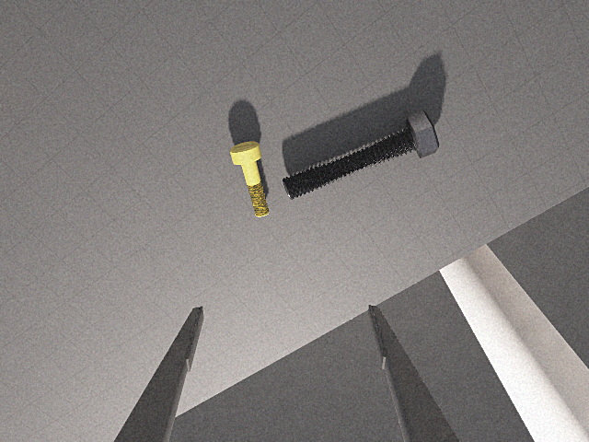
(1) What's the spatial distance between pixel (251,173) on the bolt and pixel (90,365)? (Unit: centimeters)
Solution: About 23.1 cm.
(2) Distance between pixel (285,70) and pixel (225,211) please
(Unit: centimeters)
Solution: About 10.4 cm.
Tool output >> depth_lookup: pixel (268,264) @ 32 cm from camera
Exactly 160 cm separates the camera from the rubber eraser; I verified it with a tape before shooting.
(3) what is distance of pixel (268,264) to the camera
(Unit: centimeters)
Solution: 32 cm.
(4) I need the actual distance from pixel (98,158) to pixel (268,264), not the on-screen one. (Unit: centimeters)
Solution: About 13.8 cm.
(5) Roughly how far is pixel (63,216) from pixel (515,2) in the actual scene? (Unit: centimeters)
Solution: About 31.9 cm.
